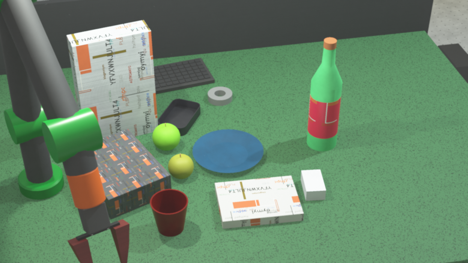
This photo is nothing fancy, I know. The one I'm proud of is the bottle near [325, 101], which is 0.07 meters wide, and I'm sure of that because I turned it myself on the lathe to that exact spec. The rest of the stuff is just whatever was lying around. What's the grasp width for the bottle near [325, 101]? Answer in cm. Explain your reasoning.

Actual span ~ 7.0 cm (as stated)
Answer: 7.0 cm
